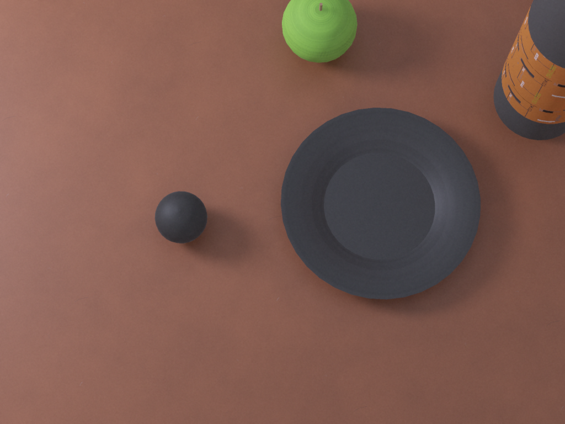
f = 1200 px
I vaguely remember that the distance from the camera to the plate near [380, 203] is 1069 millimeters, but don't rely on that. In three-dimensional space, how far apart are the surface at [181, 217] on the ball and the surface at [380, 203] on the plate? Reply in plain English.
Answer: approx 169 millimeters
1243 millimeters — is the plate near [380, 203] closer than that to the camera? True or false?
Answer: true
